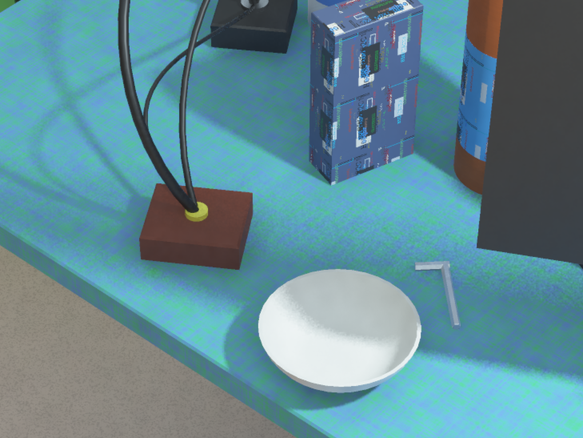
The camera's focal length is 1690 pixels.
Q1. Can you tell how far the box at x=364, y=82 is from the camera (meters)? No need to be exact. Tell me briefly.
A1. Roughly 1.5 metres.

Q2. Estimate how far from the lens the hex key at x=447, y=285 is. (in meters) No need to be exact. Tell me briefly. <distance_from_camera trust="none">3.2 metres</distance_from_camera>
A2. It's roughly 1.46 metres from the lens.

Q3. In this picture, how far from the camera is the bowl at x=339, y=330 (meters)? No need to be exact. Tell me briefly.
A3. Its depth is about 1.42 metres.

